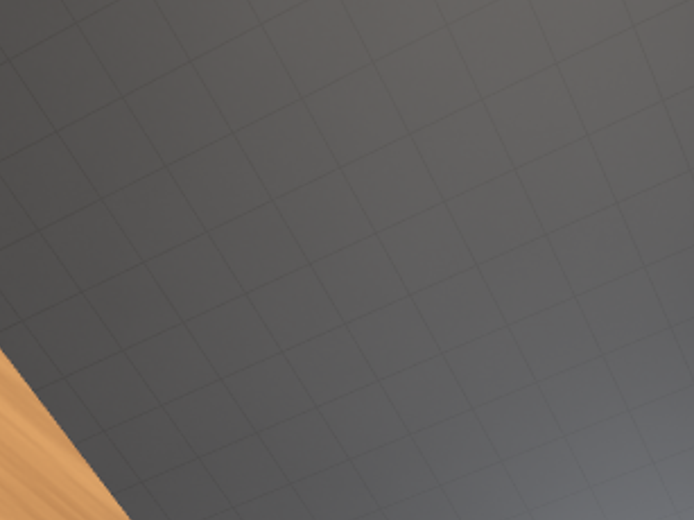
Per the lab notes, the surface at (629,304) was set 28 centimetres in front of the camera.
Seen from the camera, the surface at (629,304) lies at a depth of 28 centimetres.
